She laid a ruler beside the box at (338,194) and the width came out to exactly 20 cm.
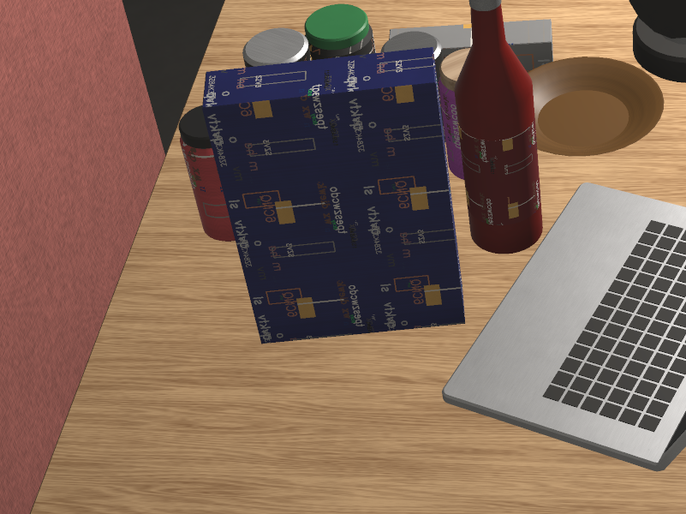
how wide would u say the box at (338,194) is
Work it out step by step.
Actual span ≈ 20.0 cm (given)
So the width is 20.0 cm.
